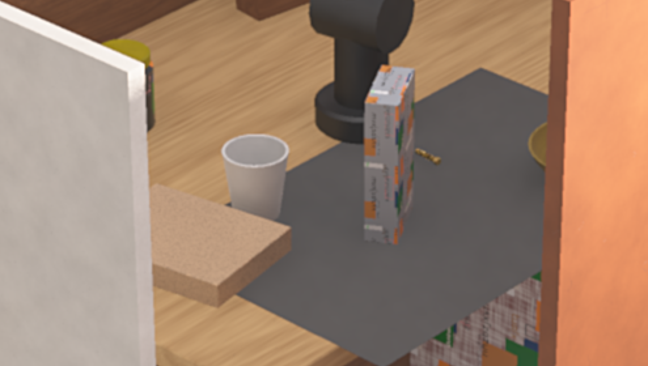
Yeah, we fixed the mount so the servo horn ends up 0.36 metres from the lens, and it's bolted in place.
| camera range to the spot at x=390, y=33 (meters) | 3.36 |
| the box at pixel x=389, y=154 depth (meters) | 3.17 |
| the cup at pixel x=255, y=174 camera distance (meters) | 3.22 |
